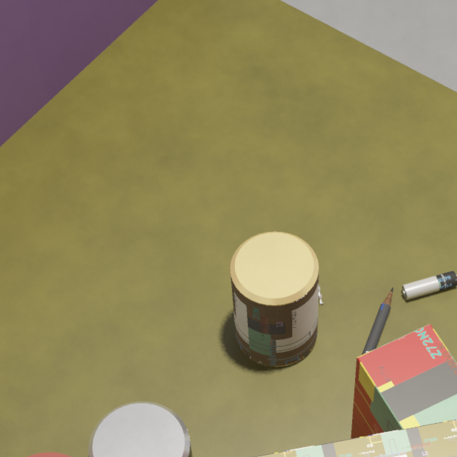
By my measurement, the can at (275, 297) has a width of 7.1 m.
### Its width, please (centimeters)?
I think there's been a mix-up: it looks like 7.1 cm, not 7.1 m.

